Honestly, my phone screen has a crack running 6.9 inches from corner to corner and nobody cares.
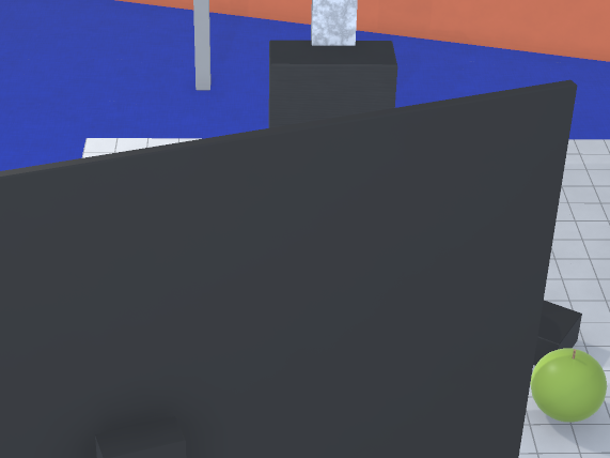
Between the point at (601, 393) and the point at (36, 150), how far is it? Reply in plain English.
My estimate is 96.8 inches.
